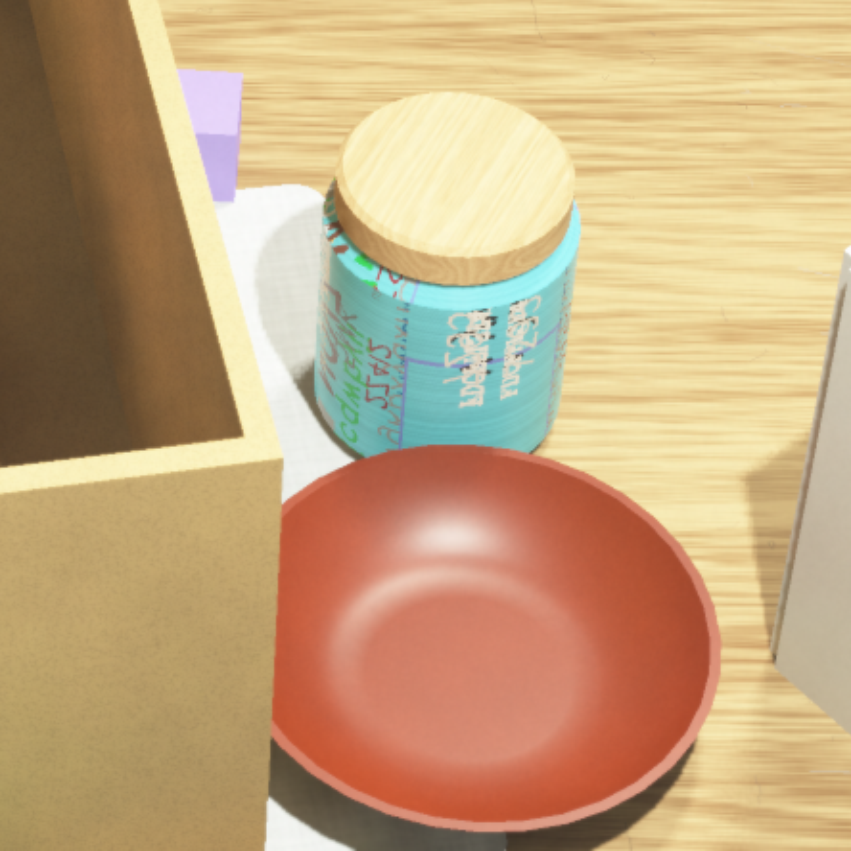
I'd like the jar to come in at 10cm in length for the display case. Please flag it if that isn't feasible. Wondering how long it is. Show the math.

Distance from the camera ≈ 103.2 cm
Edge pixels: (439, 443), (458, 93)
Span in the image = sqrt((458 - 439)^2 + (443 - 93)^2) = 351 px
Focal length ≈ 3560 px
True span = distance from the camera * span in the image / focal length = 103.2 * 351 / 3560 = 10.2 cm
